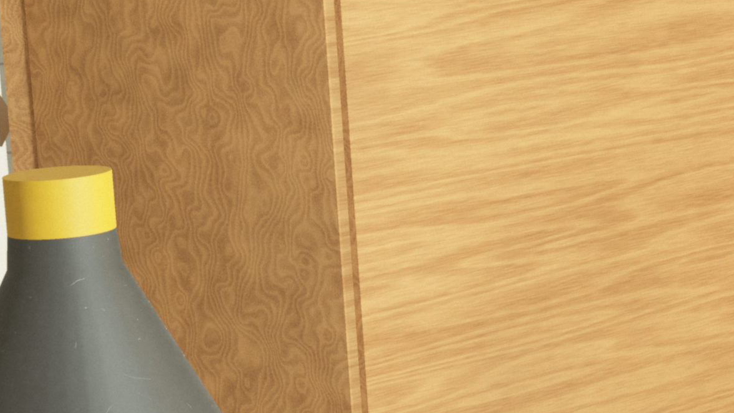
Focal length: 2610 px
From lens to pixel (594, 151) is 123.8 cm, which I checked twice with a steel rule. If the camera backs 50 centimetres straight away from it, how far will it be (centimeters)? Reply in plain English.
It works out to 173.8 centimetres.

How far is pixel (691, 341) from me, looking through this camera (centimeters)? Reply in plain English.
129.5 centimetres from the camera.

